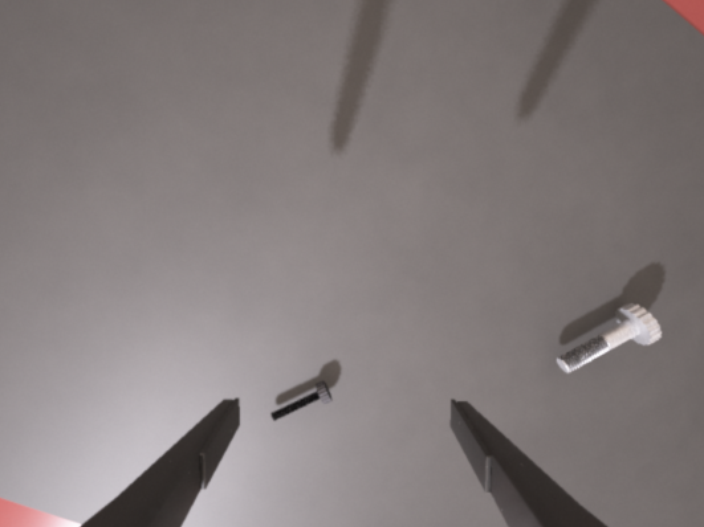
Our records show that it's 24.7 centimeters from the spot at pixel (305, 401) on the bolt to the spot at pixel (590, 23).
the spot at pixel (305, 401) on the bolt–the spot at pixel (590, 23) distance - 24.7 centimeters
